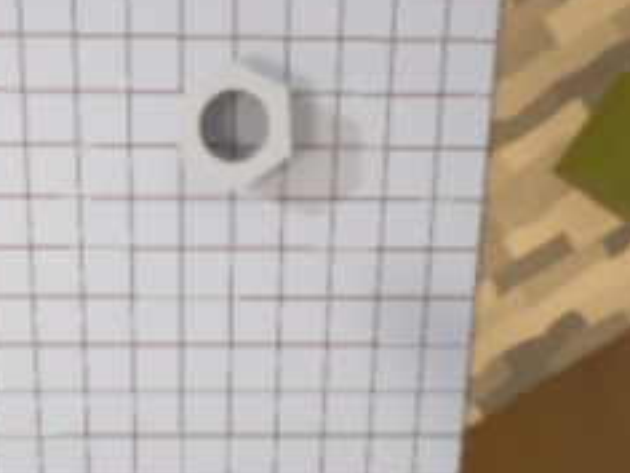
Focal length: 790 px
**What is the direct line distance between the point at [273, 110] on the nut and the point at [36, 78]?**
0.088 m

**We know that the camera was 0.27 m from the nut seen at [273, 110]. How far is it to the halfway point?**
0.135 m

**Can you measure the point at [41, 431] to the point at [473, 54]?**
0.213 m

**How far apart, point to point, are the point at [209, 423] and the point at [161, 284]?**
0.058 m

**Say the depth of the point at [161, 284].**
0.292 m

